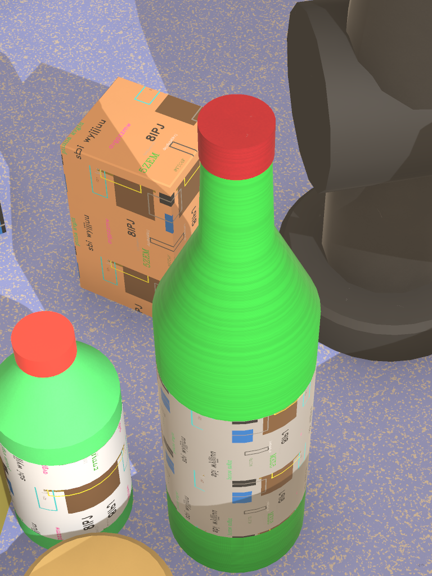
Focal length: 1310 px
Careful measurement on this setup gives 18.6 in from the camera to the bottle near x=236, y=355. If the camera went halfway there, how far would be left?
9.3 in
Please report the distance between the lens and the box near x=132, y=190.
24.4 in
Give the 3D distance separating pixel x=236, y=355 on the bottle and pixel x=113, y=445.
4.3 in
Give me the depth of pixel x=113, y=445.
22.1 in
